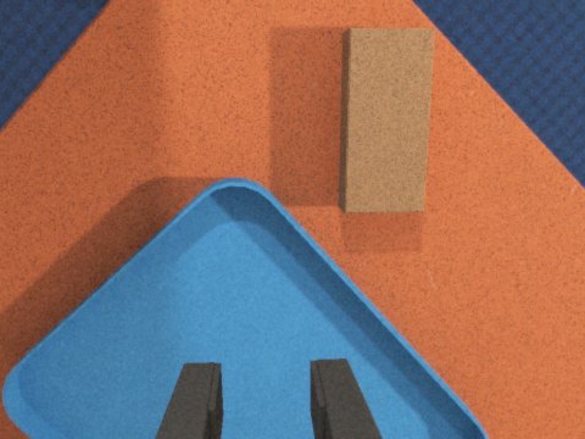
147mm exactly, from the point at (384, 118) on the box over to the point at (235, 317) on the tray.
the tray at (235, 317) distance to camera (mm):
324
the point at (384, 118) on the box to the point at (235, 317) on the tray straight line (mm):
147
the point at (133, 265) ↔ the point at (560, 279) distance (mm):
265
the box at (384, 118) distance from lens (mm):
287
